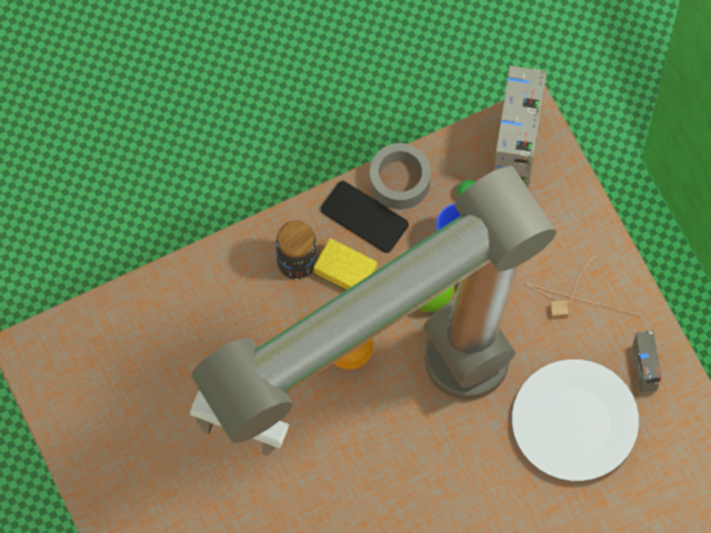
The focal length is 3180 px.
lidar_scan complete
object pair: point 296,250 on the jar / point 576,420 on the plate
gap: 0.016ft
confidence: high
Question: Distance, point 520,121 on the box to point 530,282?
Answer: 1ft.

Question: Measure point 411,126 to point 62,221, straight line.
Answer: 2.4ft.

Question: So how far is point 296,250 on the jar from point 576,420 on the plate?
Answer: It looks closer to 1.8ft, so I'd double-check that 0.016ft.

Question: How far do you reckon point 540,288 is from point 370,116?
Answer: 3.2ft.

